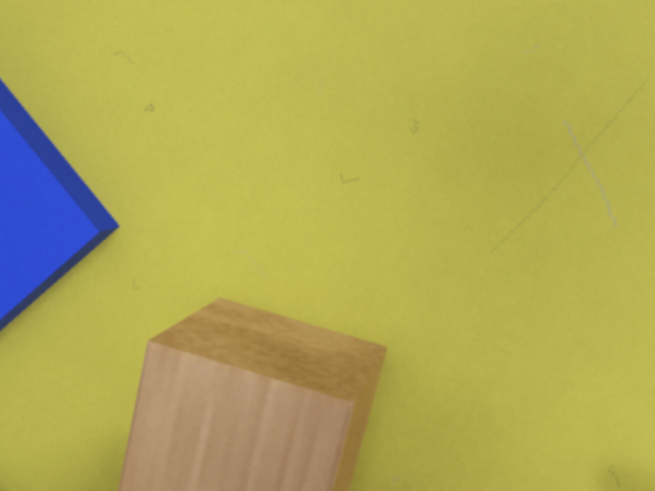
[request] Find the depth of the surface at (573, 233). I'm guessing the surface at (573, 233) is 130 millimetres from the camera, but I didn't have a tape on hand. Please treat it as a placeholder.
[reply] ~160 millimetres
